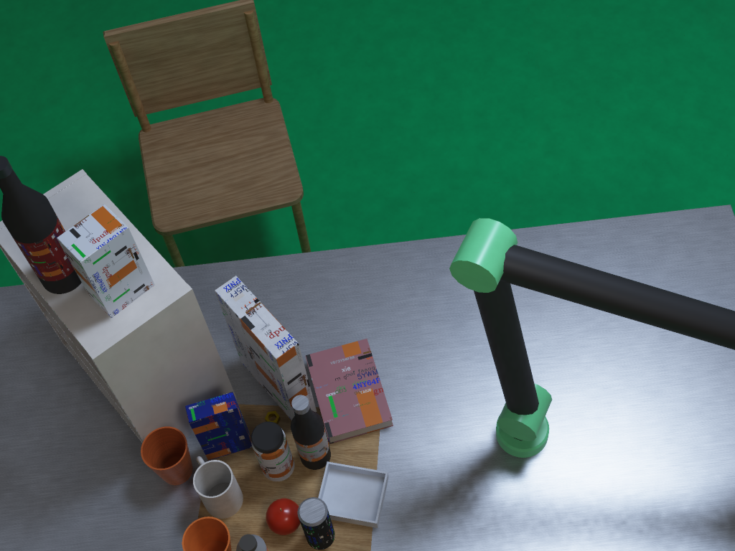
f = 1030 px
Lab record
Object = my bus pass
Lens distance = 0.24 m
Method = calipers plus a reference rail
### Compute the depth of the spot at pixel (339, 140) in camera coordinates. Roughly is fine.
3.7 m

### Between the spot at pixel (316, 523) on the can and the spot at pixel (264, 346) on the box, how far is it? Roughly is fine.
0.3 m

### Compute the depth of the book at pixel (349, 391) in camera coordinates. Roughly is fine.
2 m

